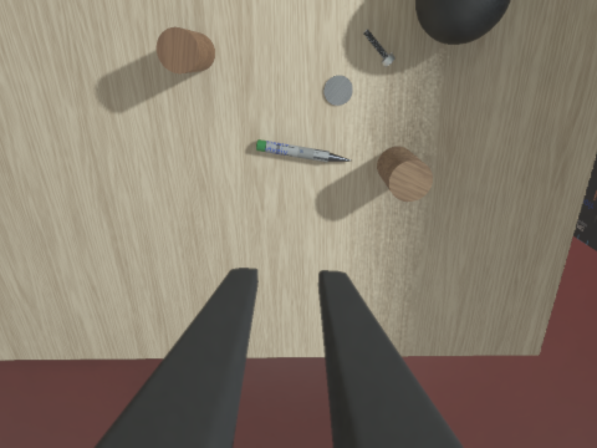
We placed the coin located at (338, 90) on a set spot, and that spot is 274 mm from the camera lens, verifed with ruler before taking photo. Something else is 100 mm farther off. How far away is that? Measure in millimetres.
374 mm.

